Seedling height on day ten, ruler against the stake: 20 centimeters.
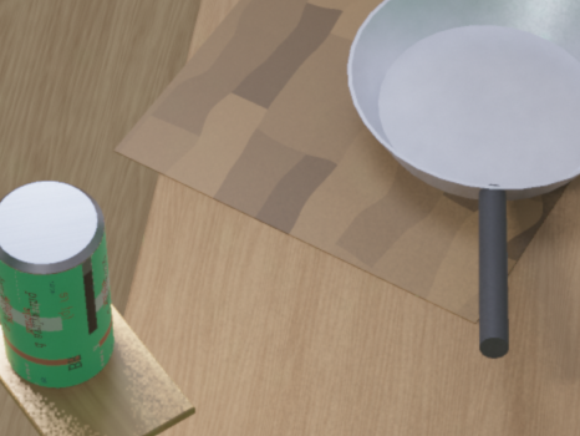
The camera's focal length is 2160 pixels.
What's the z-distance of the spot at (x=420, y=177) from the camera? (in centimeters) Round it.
174 centimeters
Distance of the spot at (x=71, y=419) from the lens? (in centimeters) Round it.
127 centimeters
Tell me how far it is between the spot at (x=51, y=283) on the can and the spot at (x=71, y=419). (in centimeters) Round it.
11 centimeters
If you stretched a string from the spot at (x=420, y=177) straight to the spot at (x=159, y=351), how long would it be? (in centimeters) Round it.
26 centimeters
